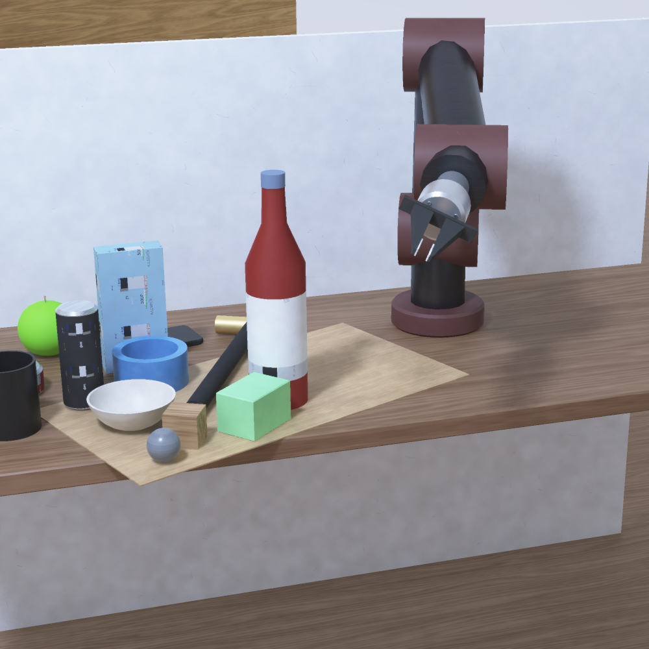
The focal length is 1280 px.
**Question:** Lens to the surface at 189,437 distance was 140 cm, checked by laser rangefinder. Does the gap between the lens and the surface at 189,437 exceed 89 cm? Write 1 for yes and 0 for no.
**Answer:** 1

